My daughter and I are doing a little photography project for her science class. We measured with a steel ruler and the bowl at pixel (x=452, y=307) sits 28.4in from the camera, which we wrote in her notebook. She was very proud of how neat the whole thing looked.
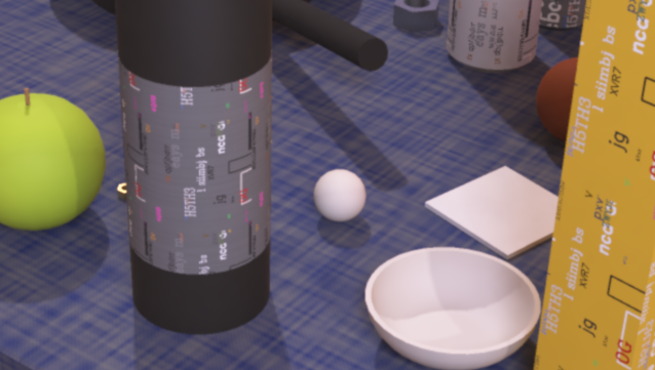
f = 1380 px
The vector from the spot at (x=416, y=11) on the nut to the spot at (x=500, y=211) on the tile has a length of 9.5in.
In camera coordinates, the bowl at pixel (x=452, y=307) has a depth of 28.4in.
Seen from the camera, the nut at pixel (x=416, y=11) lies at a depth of 39.2in.
